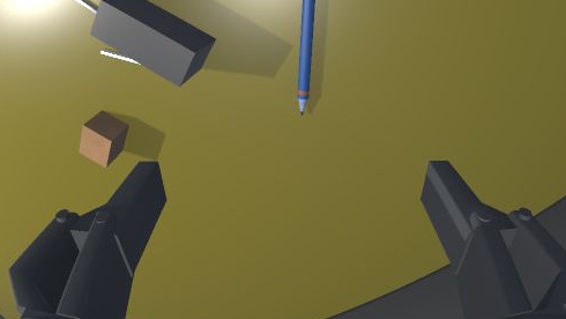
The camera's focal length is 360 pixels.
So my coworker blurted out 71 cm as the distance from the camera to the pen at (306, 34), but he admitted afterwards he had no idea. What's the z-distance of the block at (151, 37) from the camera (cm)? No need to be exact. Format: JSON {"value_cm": 24}
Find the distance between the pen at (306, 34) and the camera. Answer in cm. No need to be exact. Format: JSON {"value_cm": 26}
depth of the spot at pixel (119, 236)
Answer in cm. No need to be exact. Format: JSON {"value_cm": 9}
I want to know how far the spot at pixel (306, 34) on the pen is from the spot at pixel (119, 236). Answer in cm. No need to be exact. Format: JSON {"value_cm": 22}
